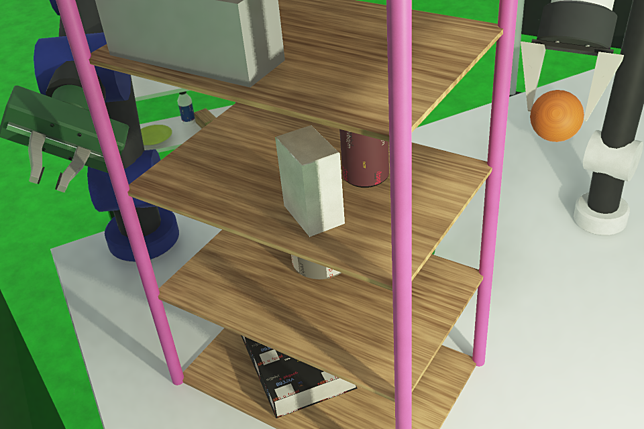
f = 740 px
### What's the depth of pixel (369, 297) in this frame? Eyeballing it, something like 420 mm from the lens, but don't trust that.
938 mm.

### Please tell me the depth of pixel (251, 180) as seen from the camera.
865 mm.

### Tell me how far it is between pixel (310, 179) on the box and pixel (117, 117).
566 mm.

